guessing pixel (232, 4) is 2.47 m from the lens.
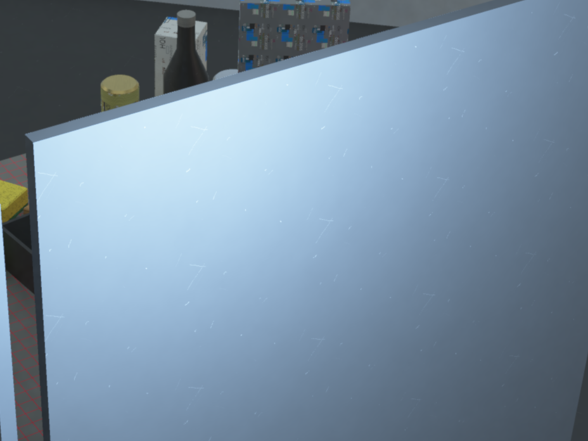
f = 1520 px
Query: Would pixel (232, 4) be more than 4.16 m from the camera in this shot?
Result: Yes
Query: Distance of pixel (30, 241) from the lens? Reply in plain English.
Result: Around 2.39 m.
